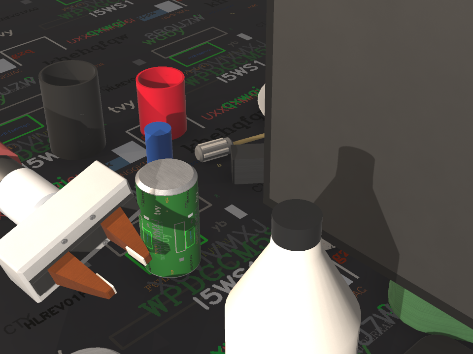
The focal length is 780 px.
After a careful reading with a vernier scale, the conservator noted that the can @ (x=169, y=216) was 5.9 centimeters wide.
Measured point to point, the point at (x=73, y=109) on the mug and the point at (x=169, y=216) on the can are 25.9 centimeters apart.
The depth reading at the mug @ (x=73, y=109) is 94.1 centimeters.
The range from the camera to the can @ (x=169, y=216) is 75.2 centimeters.
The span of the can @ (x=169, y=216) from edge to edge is 5.9 centimeters.
